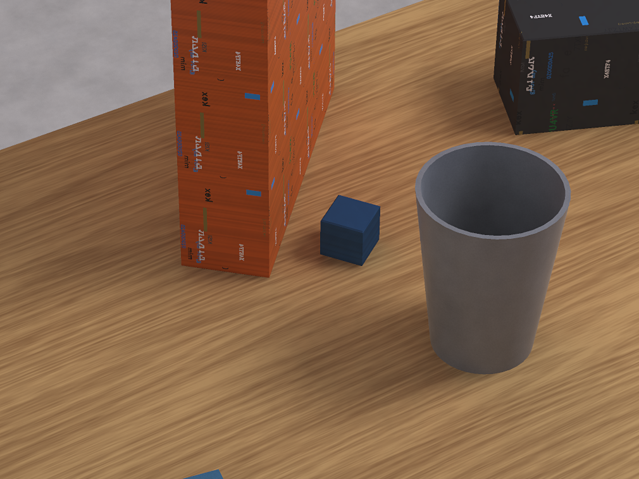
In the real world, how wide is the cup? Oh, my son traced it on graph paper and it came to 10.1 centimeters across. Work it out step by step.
Physical size ≈ 10.1 cm (as stated)
Answer: 10.1 cm
